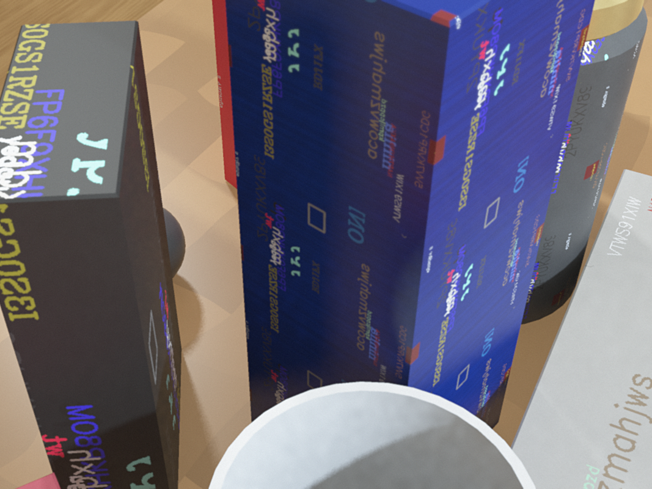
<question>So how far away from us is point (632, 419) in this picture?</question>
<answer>It's about 321 millimetres away.</answer>
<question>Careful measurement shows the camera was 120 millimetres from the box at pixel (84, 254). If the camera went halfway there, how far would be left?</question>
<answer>That would be 60 millimetres.</answer>
